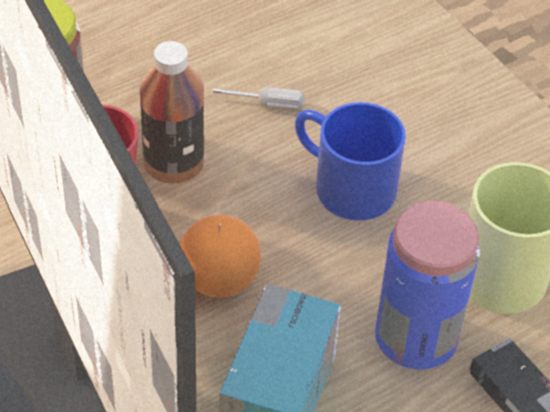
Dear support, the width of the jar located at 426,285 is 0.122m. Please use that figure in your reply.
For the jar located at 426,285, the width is 0.122m.
